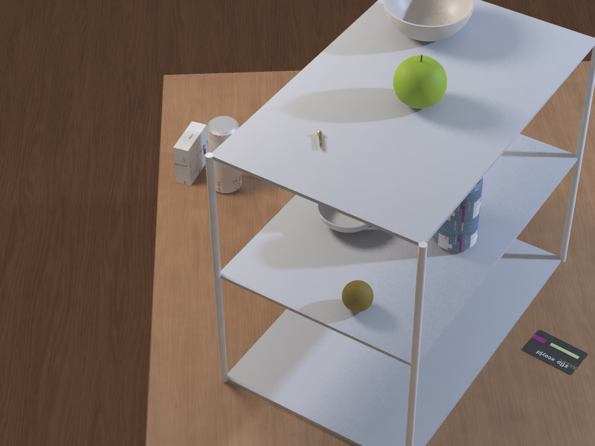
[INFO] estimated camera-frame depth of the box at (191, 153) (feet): 7.8
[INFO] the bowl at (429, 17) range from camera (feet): 6.6
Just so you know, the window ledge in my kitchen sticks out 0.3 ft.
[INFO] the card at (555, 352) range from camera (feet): 7
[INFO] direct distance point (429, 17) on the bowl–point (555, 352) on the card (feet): 1.8
